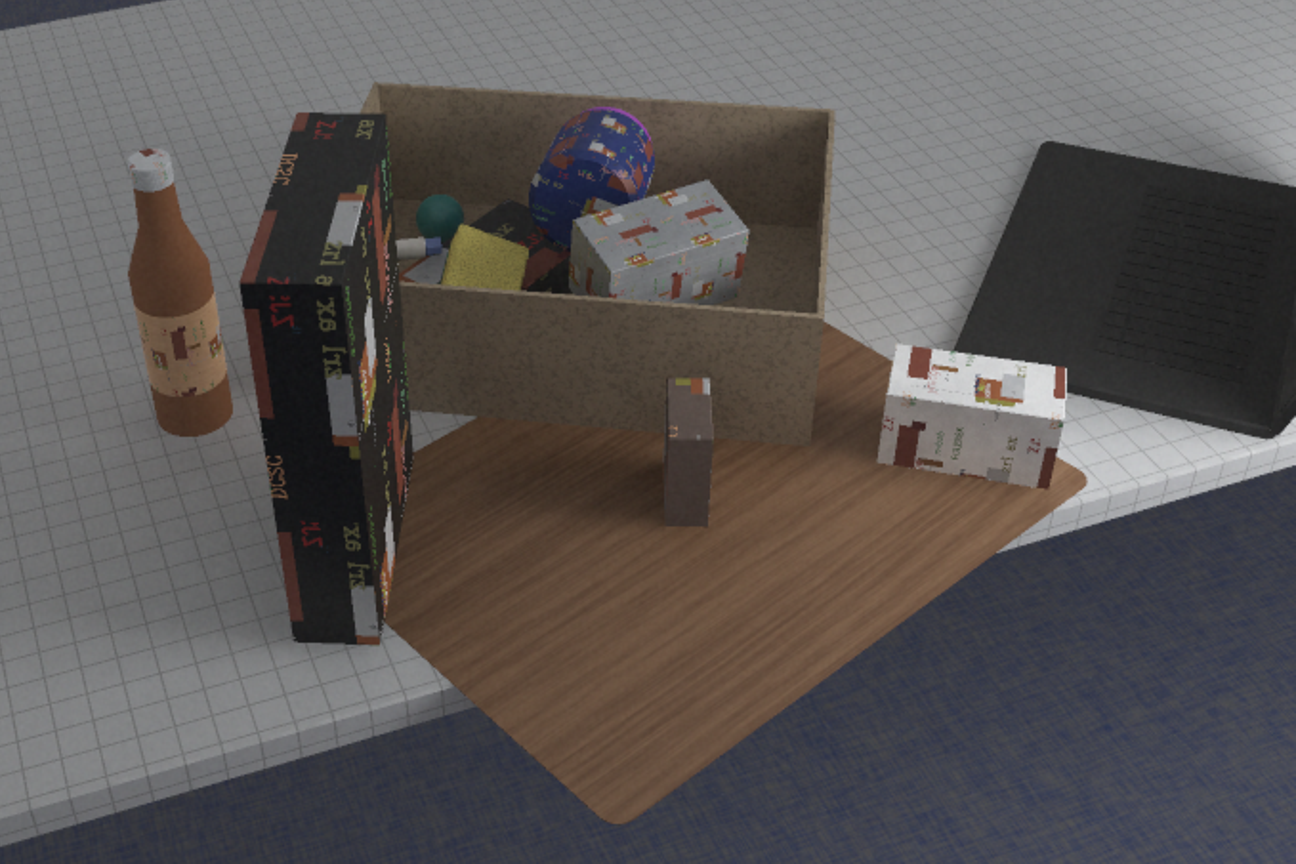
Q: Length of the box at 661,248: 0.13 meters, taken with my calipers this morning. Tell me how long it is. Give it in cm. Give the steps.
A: Real size ≈ 13.0 cm (your figure)
No estimate is needed, so the answer is 13.0 cm.
